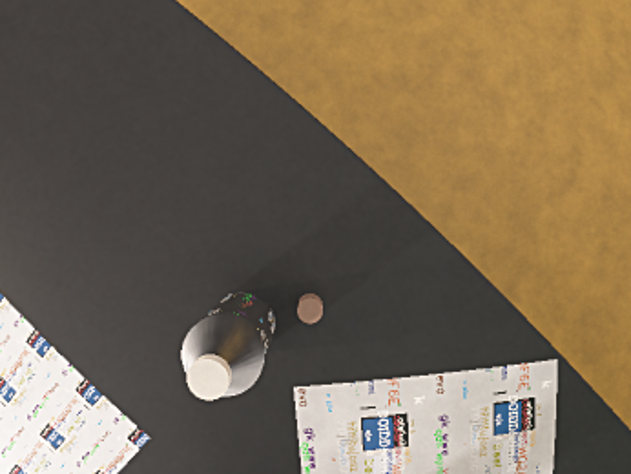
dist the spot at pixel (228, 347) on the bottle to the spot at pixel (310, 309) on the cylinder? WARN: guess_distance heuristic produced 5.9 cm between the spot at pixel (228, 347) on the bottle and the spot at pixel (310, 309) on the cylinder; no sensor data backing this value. It comes to 15.3 cm.
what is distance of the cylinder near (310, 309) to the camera Looks like 55.2 cm.
